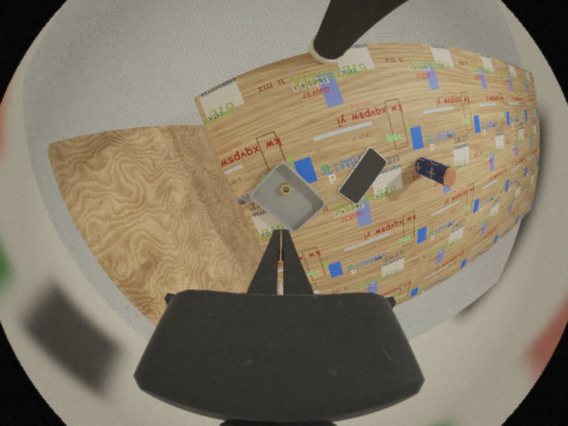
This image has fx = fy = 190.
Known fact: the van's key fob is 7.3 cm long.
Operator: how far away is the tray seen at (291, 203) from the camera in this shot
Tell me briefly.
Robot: Around 50 cm.
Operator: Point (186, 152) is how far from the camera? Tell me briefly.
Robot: About 60.3 cm.
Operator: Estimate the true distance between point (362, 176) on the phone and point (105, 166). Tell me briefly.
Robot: Somewhere around 60.7 cm.
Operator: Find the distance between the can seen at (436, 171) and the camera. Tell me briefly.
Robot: About 36.4 cm from the camera.
